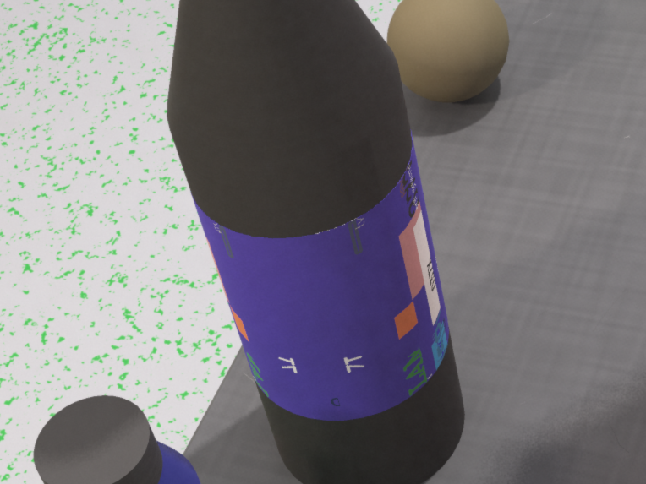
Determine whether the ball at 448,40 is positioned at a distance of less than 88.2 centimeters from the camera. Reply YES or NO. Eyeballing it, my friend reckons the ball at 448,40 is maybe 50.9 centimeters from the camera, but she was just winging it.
YES
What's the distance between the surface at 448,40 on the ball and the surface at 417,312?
~15.9 centimeters
